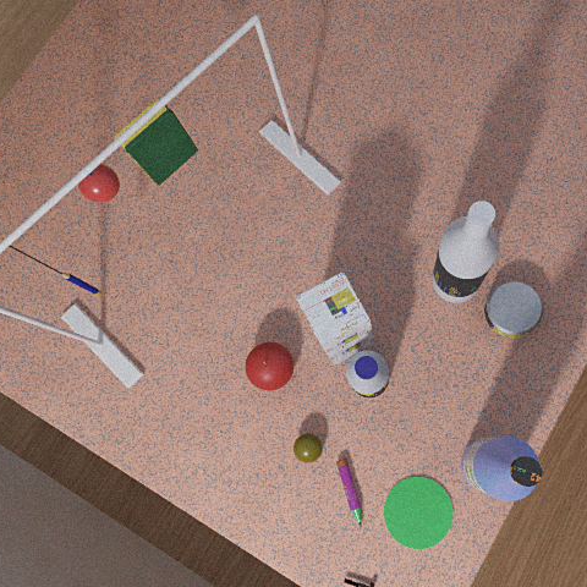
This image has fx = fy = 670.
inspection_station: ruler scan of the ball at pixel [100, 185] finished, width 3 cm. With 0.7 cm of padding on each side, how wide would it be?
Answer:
4.4 cm
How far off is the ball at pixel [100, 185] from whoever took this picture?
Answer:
approx. 54.7 cm
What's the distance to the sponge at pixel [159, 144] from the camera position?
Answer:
approx. 59 cm
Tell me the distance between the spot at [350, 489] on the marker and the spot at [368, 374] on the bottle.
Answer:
approx. 16 cm
